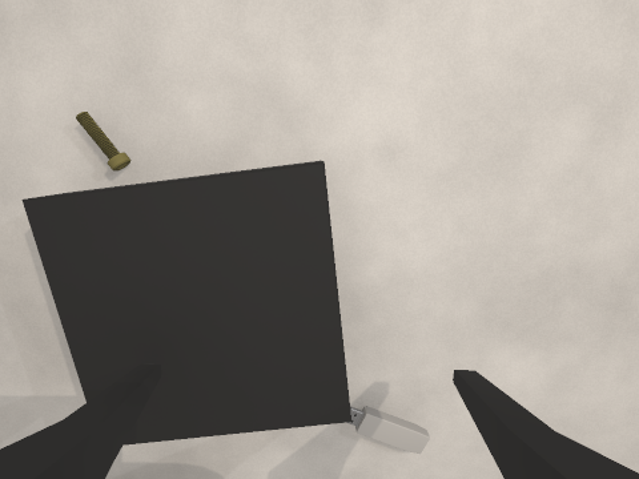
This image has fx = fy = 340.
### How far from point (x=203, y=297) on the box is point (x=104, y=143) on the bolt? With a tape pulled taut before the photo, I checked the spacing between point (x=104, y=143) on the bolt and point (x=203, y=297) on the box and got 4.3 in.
4.3 in

